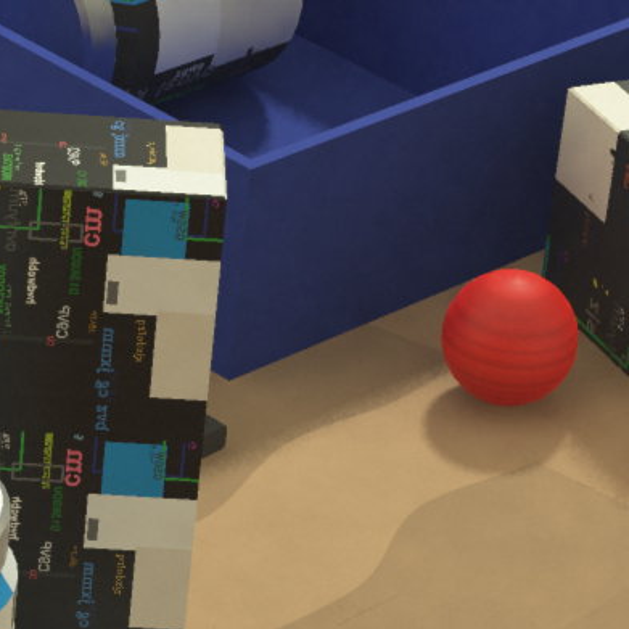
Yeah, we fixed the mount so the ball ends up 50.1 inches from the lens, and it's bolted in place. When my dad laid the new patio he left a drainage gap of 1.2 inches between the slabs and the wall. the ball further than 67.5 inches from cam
No.
